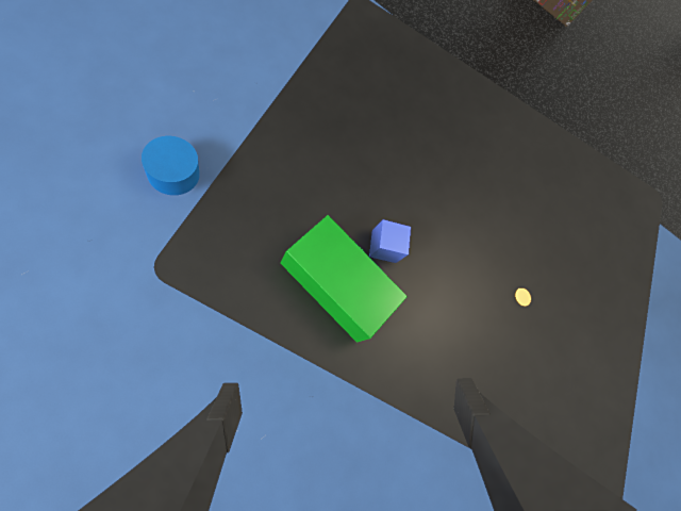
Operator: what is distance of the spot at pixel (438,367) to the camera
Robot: 0.391 m.
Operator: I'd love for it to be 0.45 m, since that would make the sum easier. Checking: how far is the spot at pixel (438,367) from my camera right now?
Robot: 0.391 m.
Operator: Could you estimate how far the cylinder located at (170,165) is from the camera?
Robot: 0.348 m.
